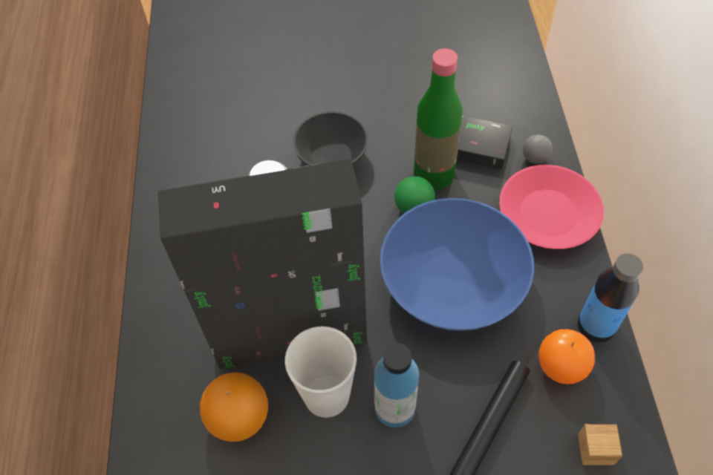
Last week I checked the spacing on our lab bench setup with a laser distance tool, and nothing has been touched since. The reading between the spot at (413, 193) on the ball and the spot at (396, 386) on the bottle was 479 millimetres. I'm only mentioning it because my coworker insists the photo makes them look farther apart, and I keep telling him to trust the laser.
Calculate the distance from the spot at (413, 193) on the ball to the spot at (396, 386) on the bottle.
479 millimetres, as you mentioned.
